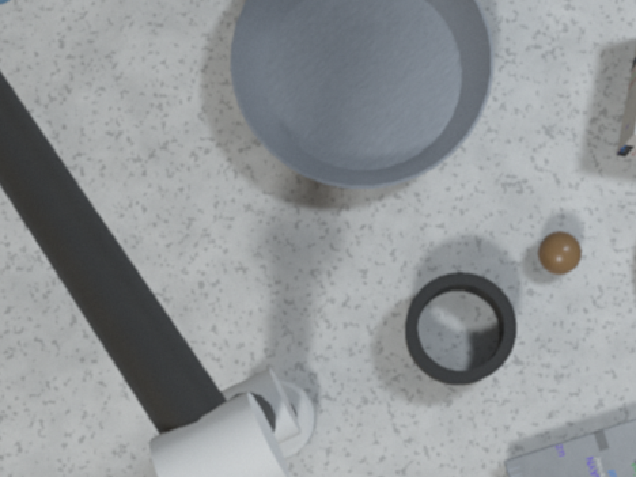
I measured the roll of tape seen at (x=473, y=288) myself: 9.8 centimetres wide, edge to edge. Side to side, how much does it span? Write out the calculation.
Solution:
Actual size ≈ 9.8 cm, as given
So the width is 9.8 cm.
